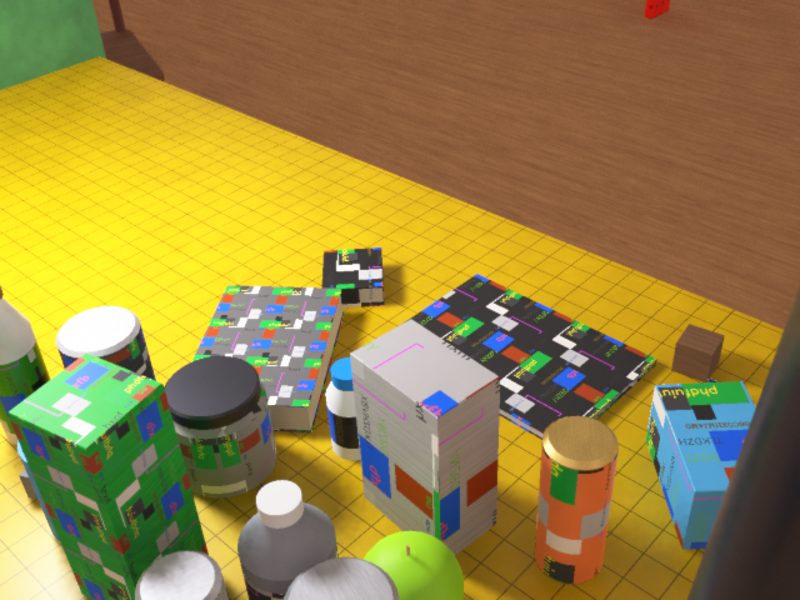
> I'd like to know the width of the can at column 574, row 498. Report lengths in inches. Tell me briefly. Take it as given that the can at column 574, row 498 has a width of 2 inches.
From what you told me, 2 inches.
